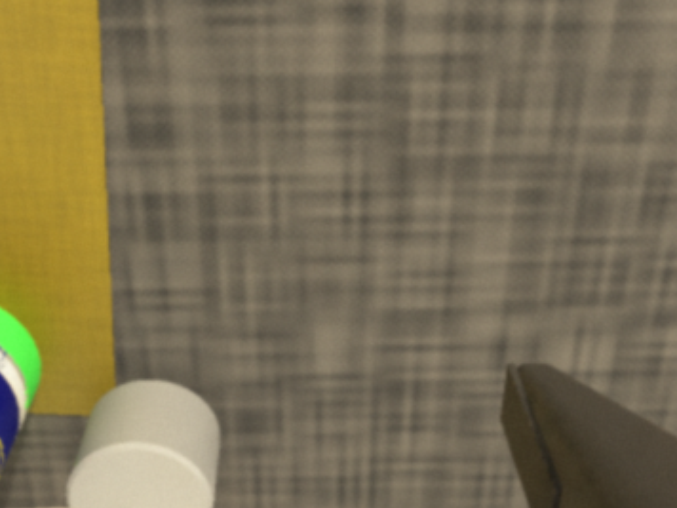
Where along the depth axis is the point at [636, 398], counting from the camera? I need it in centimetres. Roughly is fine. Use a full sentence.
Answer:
In camera coordinates, the point at [636, 398] has a depth of 29 cm.
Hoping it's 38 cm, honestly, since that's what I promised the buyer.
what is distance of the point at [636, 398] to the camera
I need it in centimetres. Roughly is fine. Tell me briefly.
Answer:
The depth of the point at [636, 398] is 29 cm.
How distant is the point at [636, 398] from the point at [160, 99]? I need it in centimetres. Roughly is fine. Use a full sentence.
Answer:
The segment joining the point at [160, 99] and the point at [636, 398] has a length of 17 cm.
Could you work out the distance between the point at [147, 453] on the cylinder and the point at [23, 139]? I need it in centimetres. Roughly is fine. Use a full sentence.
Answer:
A string stretched from the point at [147, 453] on the cylinder to the point at [23, 139] would measure 9 cm.
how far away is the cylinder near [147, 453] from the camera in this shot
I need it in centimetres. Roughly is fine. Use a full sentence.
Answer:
Along the camera's viewing axis, the cylinder near [147, 453] is 25 cm out.
